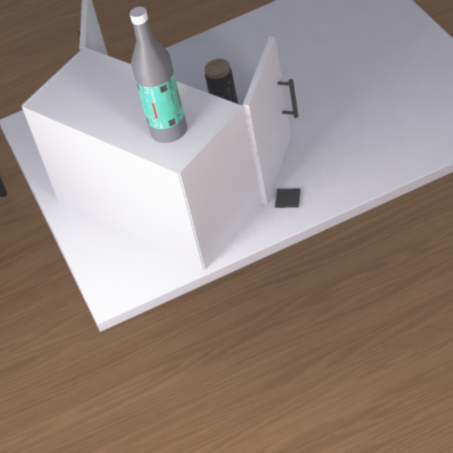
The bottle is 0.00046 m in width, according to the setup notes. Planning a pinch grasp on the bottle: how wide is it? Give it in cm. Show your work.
0.00046 m can't be right, so I'll go by the picture.
Depth ≈ 215.9 cm
Opposite edges: (135, 79), (172, 70)
Apparent size = √((172 − 135)² + (79 − 70)²) = 38 px
Focal length ≈ 1130 px
Physical size = depth × apparent size ÷ focal length = 215.9 × 38 ÷ 1130 = 7.3 cm
